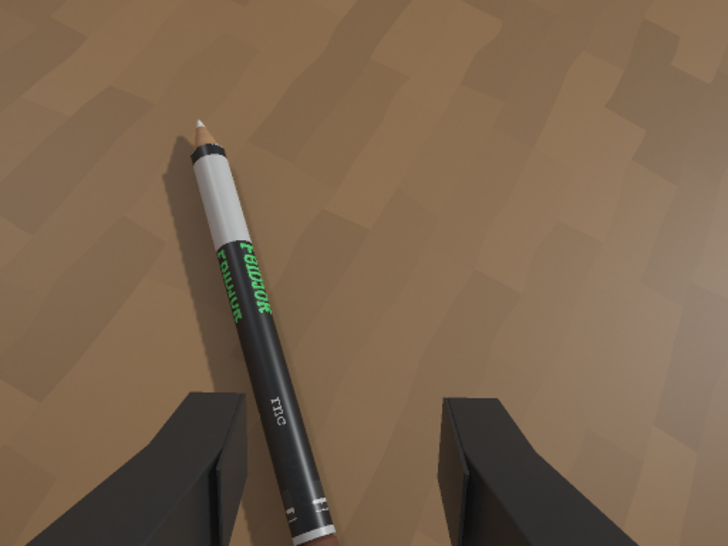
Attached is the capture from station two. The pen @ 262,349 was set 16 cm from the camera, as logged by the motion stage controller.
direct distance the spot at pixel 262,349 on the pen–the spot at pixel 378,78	10 cm
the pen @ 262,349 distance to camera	16 cm
